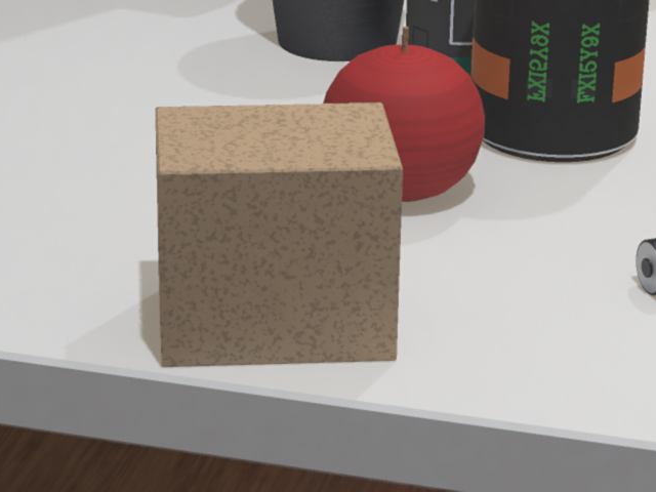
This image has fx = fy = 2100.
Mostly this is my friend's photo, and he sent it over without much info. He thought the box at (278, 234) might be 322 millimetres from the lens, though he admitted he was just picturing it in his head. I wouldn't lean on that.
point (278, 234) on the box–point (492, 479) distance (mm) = 109
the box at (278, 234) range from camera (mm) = 703
